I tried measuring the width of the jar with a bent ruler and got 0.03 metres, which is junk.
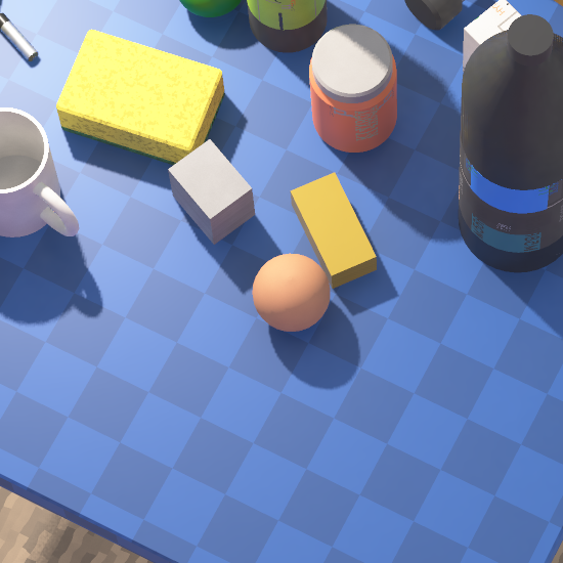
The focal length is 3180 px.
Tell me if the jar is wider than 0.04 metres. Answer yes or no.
yes
